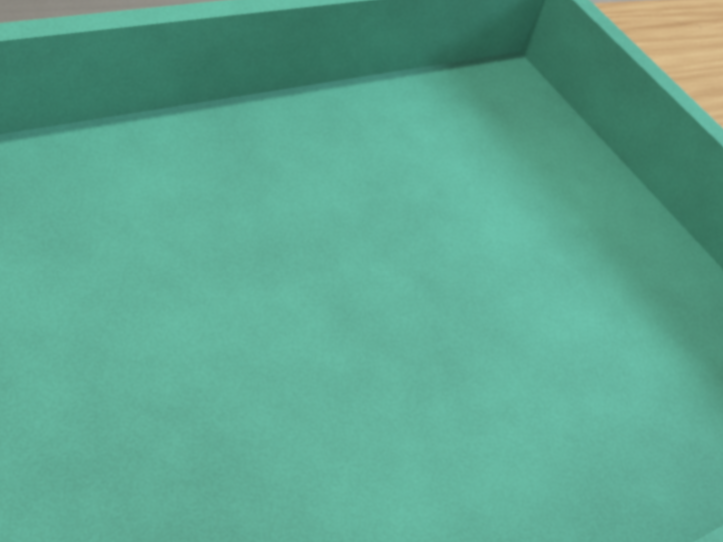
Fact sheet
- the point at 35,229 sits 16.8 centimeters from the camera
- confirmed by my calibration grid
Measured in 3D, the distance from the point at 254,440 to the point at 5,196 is 6.8 centimeters.
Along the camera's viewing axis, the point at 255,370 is 16 centimeters out.
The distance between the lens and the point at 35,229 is 16.8 centimeters.
